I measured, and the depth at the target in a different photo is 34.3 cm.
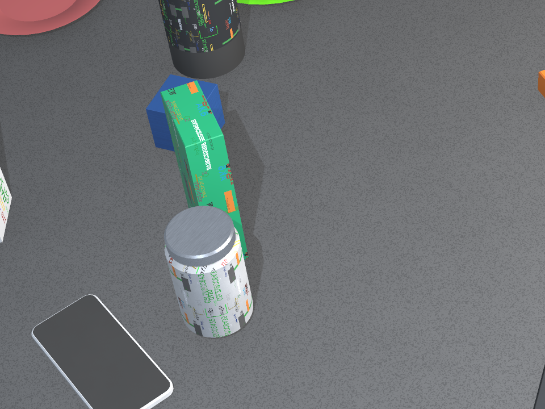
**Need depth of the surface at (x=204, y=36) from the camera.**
146.2 cm

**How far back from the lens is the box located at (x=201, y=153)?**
119 cm

